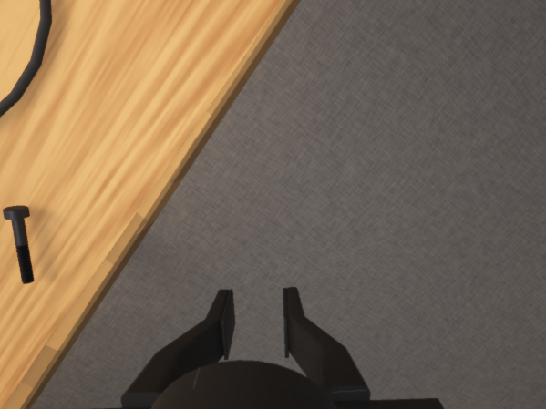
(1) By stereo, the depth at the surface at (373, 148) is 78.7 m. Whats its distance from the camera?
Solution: It looks closer to 78.7 centimetres, so I'd double-check that 78.7 m.
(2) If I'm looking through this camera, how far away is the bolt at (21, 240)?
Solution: 15.2 centimetres
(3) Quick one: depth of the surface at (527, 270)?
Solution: 88.4 centimetres
